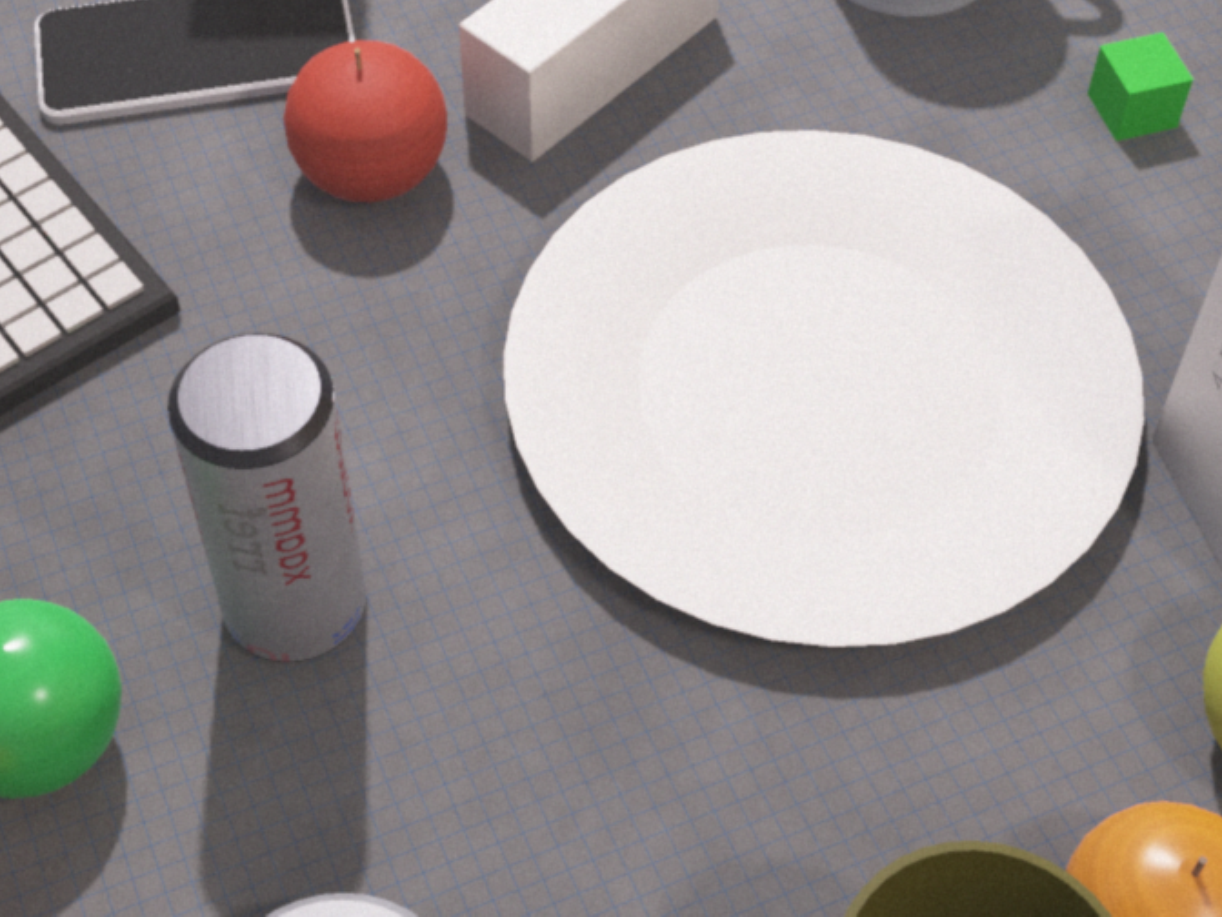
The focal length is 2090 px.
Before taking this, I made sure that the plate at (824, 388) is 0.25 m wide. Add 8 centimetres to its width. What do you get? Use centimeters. 33
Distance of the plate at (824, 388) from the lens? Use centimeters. 83.5
